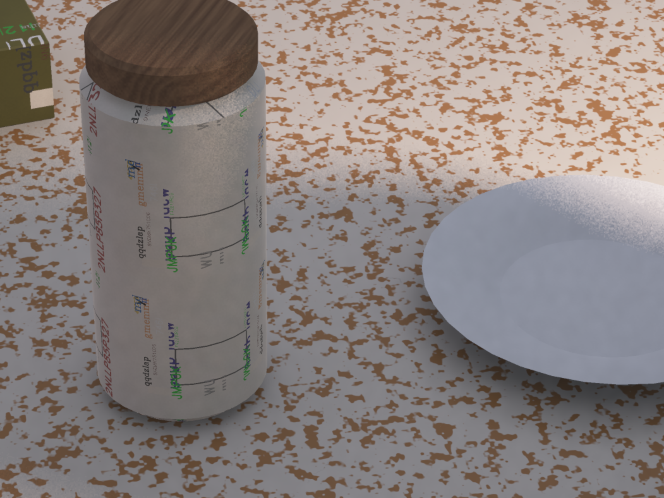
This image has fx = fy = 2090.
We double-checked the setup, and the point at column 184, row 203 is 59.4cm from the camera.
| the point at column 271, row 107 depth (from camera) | 80.2cm. |
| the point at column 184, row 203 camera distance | 59.4cm. |
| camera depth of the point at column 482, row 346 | 65.7cm. |
